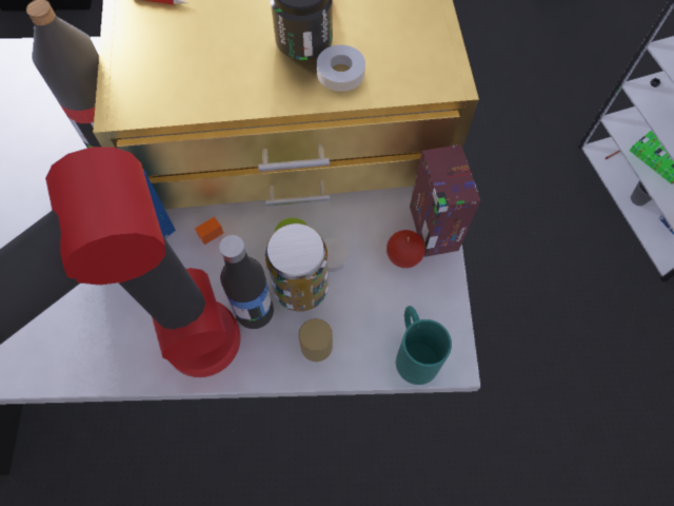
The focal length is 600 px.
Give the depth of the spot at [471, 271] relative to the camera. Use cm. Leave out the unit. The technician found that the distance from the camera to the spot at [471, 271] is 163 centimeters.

163

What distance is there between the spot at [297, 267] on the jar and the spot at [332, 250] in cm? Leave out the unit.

13

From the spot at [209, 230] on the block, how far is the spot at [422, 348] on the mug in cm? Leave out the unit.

32

